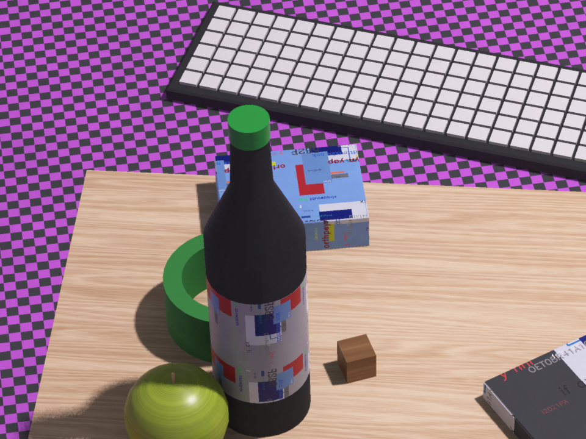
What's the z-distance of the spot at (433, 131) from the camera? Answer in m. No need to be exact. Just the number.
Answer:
2.2
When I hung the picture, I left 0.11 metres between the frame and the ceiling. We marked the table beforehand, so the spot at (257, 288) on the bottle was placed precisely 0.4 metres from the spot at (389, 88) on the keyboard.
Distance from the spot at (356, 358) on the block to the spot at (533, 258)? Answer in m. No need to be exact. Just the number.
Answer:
0.2
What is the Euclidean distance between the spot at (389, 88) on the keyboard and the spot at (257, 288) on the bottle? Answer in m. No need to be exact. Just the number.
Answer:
0.4
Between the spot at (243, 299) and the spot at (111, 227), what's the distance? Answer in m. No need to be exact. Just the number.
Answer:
0.3
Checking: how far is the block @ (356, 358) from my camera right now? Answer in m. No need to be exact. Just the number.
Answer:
1.8
